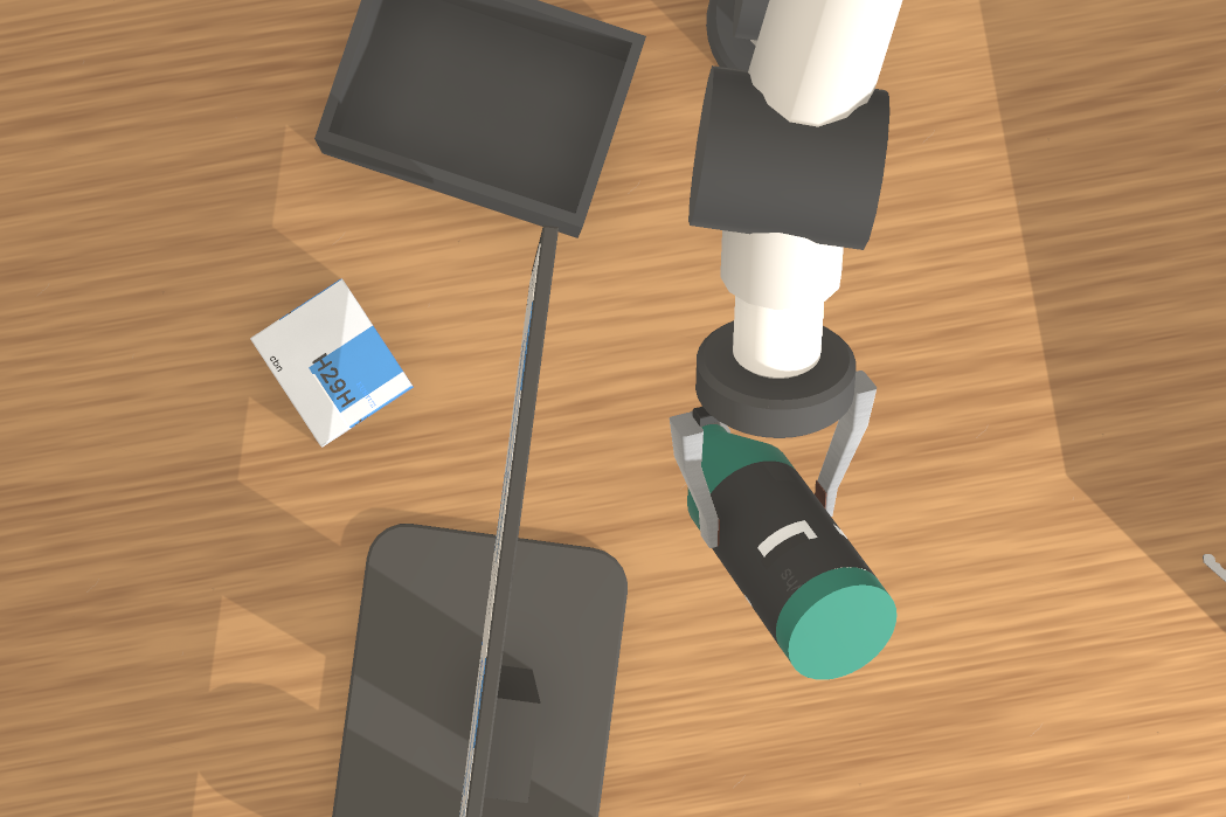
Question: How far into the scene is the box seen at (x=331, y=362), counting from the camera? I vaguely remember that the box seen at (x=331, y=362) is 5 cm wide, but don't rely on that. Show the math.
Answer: Actual size ≈ 6.9 cm
Endpoints: (286, 392), (376, 333)
Size in the image = √((376 - 286)² + (392 - 333)²) = 108 px
Focal length ≈ 2930 px
Depth = focal length × actual size / size in the image = 2930 × 6.9 / 108 = 187.2 cm
